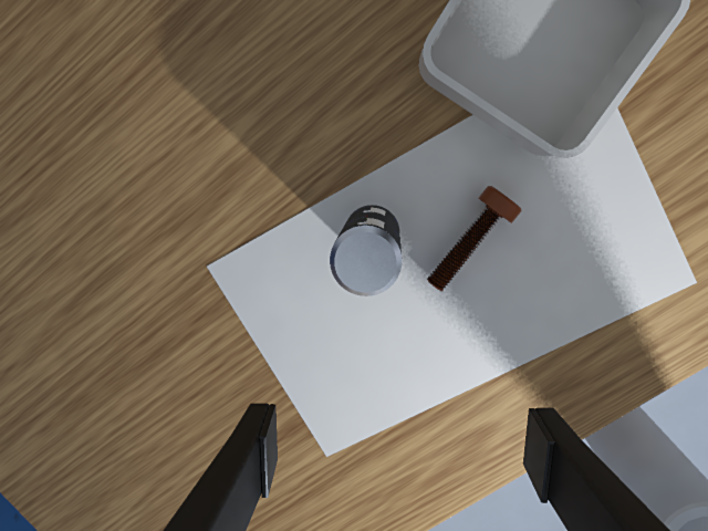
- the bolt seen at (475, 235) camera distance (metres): 0.48
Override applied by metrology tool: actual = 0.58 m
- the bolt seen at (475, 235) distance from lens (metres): 0.58
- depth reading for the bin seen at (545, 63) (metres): 0.56
